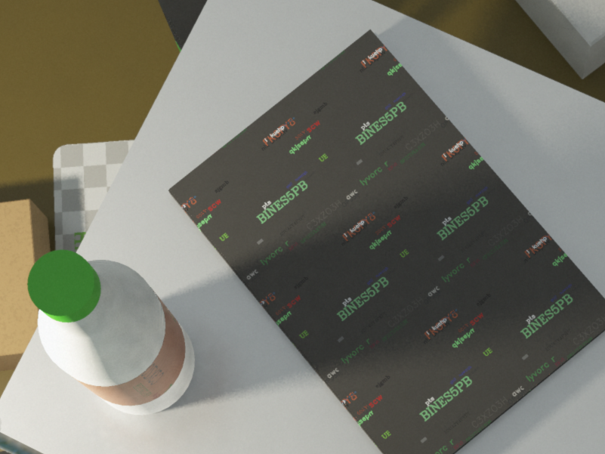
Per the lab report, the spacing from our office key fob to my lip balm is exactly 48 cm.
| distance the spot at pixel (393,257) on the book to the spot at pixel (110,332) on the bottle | 21.8 cm. |
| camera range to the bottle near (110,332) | 87.1 cm. |
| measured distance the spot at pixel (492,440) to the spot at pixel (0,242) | 53.5 cm. |
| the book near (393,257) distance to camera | 103.5 cm. |
